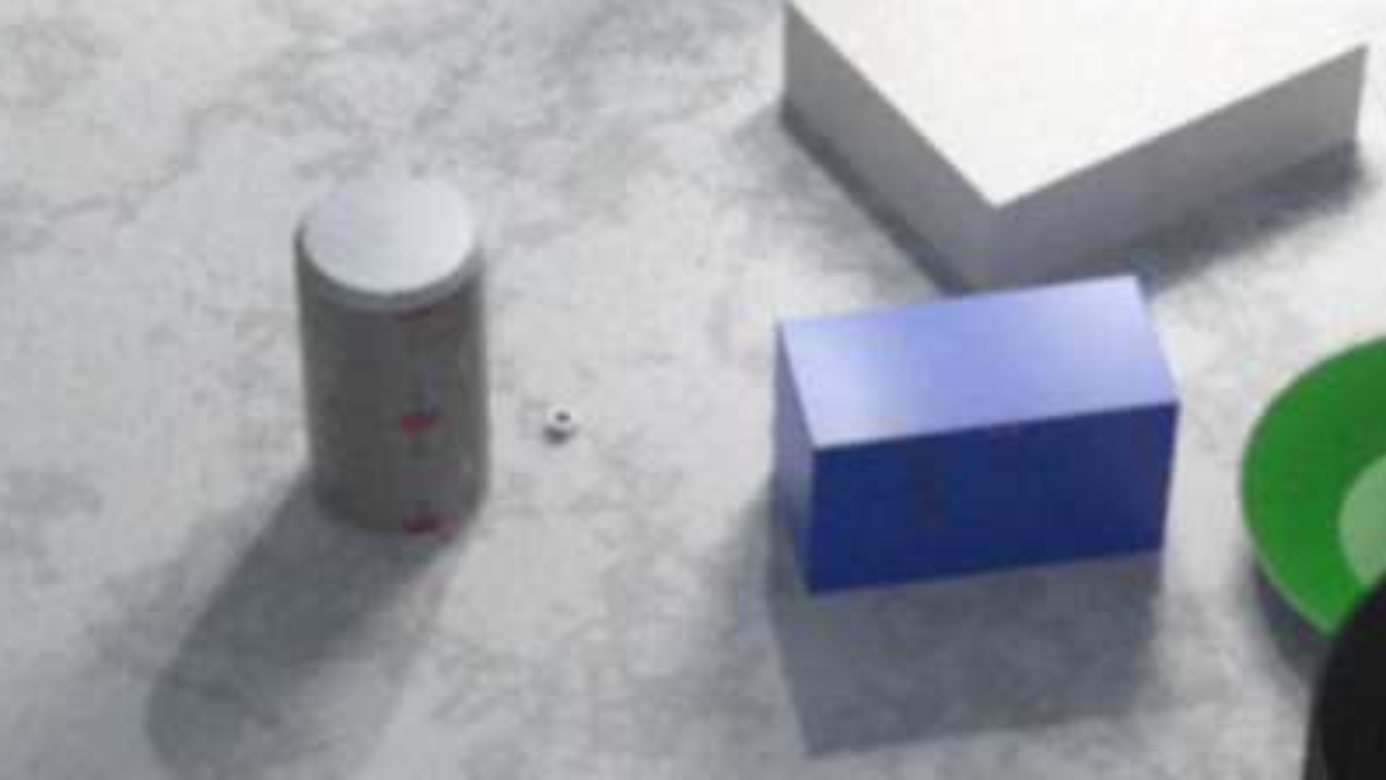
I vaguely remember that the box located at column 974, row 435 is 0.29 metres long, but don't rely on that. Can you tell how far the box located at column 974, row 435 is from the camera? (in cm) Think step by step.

True size ≈ 14.5 cm
Opposite edges: (770, 461), (1176, 410)
Apparent size = sqrt((1176 - 770)^2 + (461 - 410)^2) = 409 px
Focal length ≈ 4890 px
Distance from the camera = focal length * true size / apparent size = 4890 * 14.5 / 409 = 173.4 cm
